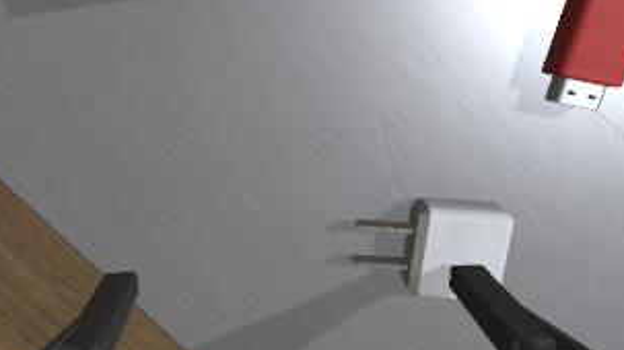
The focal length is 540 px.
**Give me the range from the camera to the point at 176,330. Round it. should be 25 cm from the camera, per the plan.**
Around 20 cm.

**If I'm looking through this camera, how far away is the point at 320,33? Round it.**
About 17 cm from the camera.

